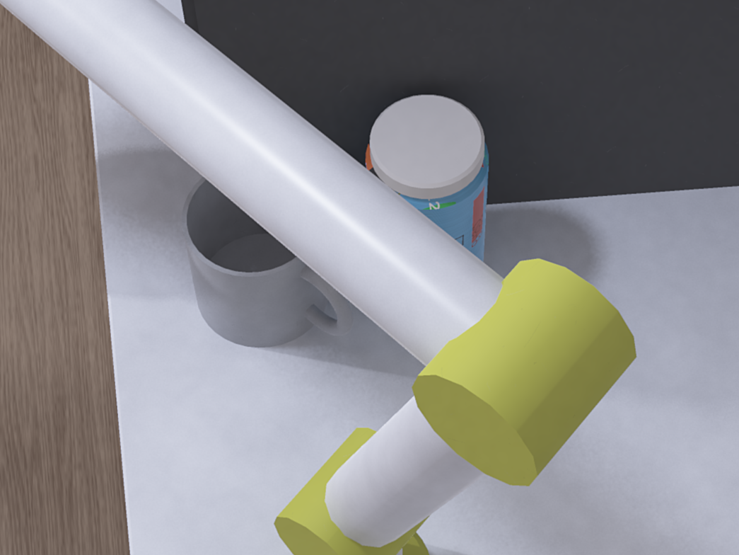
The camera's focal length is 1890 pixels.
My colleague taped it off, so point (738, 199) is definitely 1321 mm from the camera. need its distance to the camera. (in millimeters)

1321 mm from the camera.

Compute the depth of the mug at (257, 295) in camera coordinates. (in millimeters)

The depth is 1210 mm.

